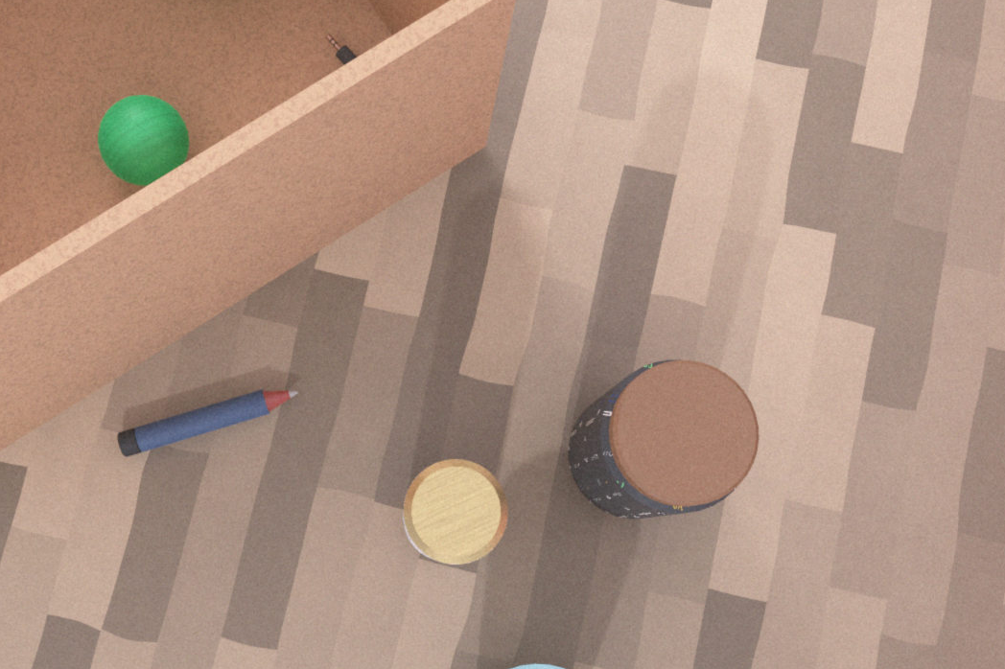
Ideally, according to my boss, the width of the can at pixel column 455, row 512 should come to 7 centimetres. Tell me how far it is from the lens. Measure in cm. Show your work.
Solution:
True size ≈ 5.2 cm
Edges: (404, 511), (507, 511)
Size in the image = 507 - 404 = 103 px
Focal length ≈ 1160 px
Distance = focal length × true size / size in the image = 1160 × 5.2 / 103 = 58.6 cm
